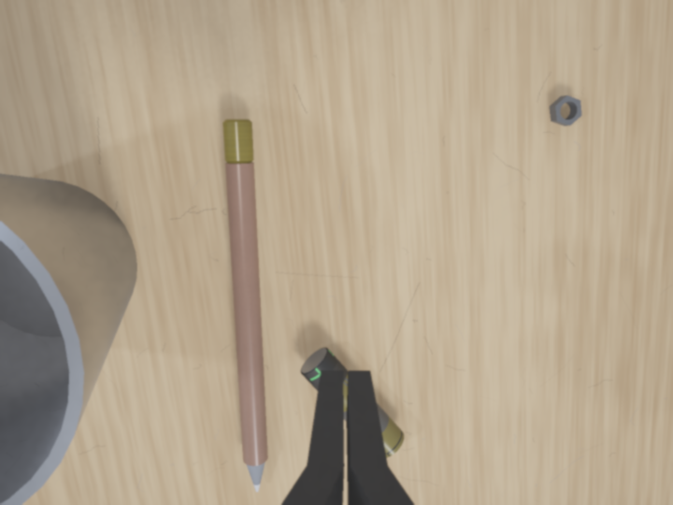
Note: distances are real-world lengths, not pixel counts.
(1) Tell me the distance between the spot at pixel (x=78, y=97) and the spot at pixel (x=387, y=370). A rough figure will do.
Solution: approx. 6 in
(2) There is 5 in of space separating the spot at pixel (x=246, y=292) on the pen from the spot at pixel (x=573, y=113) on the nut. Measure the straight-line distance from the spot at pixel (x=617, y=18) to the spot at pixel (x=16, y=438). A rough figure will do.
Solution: approx. 9 in
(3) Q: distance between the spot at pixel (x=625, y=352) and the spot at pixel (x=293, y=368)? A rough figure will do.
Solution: approx. 5 in
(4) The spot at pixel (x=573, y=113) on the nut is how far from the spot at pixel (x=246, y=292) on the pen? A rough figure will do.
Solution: 5 in
